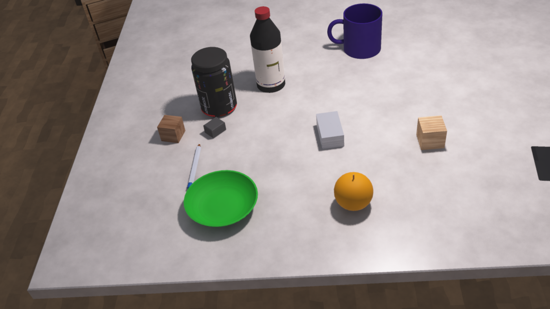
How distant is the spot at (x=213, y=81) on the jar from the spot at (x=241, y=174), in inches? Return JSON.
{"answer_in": 8.3}
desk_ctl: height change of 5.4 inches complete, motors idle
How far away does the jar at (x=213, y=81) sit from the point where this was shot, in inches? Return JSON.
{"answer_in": 44.7}
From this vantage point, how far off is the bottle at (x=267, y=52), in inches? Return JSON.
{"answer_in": 46.3}
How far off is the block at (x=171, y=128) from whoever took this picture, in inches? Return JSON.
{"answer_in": 44.7}
